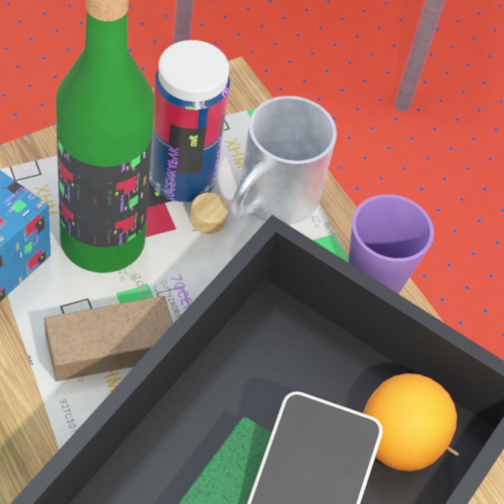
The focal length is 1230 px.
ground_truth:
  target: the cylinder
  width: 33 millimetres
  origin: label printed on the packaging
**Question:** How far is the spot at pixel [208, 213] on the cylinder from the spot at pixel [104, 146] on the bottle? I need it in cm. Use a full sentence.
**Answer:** Between the spot at pixel [208, 213] on the cylinder and the spot at pixel [104, 146] on the bottle, the distance is 19 centimetres.

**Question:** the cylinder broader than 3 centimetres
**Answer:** Yep.

